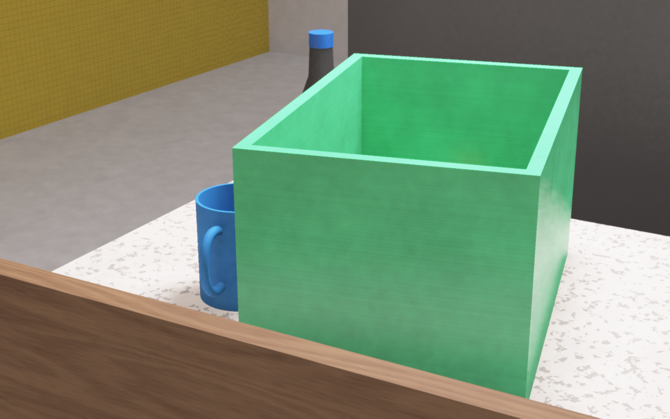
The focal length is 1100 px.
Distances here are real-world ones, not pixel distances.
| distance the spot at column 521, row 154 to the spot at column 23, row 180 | 264.5 cm |
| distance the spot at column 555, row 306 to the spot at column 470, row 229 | 29.1 cm |
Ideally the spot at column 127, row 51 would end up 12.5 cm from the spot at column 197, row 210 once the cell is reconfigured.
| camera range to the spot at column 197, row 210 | 112.8 cm |
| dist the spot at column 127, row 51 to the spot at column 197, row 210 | 352 cm |
